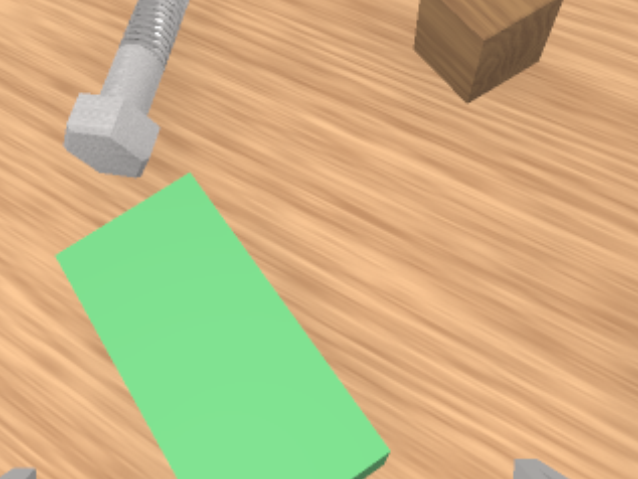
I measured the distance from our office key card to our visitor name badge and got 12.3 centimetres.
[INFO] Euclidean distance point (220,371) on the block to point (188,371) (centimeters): 0.9
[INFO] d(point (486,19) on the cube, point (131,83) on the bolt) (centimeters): 13
